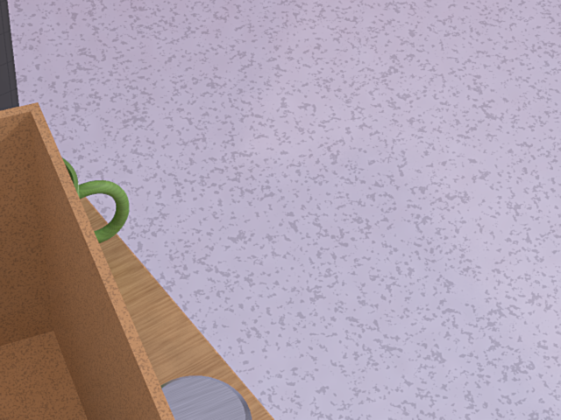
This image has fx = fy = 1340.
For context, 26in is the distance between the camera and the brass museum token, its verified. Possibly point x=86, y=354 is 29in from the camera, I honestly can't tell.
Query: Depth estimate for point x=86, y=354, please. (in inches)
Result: 32.8in
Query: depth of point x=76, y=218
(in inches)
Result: 29.1in
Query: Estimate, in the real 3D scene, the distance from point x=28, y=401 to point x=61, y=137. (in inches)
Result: 59.2in
